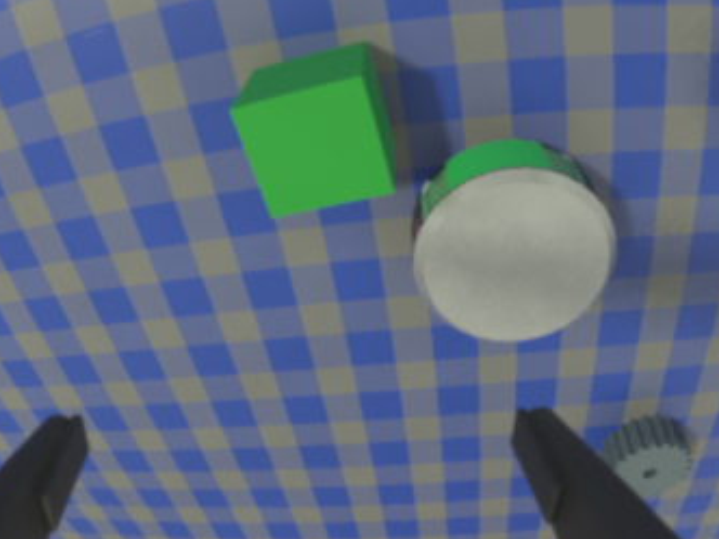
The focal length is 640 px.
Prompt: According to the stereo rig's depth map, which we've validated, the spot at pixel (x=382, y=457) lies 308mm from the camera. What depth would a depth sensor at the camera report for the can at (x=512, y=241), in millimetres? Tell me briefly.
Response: It's 200mm away.

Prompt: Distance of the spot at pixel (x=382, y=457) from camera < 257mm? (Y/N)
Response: N

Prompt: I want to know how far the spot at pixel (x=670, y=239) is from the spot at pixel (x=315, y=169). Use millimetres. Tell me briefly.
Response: Straight line: 140mm.

